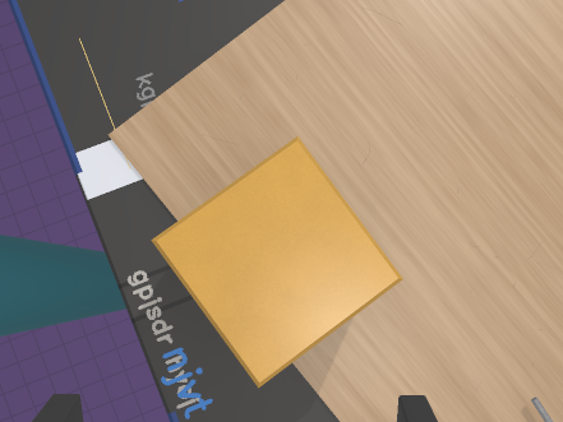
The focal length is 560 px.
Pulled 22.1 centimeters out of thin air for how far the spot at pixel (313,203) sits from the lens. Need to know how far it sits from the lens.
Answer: 20.1 centimeters
